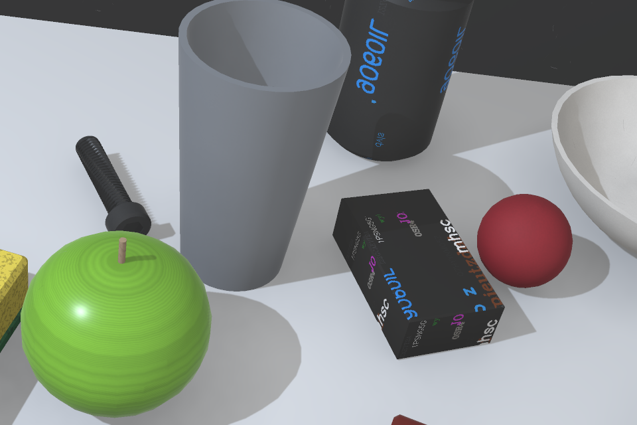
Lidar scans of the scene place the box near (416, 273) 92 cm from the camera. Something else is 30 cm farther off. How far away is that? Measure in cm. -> 122
